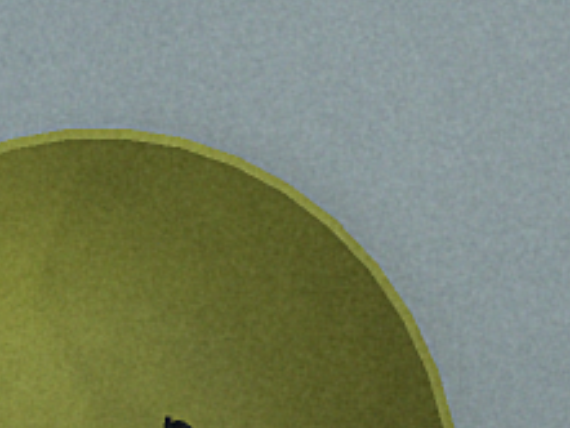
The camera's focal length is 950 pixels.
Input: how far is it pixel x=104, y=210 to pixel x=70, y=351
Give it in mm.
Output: 47mm
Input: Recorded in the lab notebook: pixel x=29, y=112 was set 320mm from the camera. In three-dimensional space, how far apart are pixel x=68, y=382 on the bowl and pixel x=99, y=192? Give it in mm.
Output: 64mm
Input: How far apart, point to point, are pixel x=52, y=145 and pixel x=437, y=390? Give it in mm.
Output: 128mm
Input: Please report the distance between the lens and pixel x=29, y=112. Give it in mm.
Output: 320mm
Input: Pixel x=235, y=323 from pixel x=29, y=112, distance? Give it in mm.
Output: 101mm
